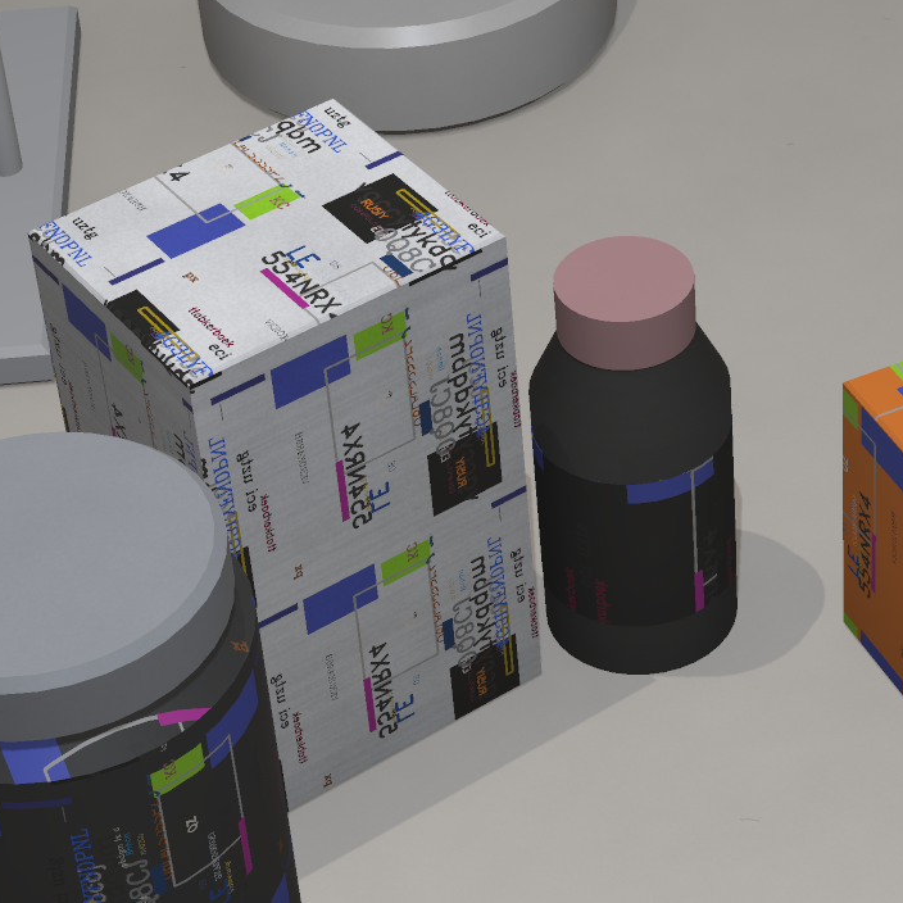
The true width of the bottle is 4.3 cm.
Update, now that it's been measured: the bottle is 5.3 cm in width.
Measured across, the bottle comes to 5.3 cm.
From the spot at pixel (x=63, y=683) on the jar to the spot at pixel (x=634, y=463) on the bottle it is 23.4 cm.
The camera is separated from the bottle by 87.7 cm.
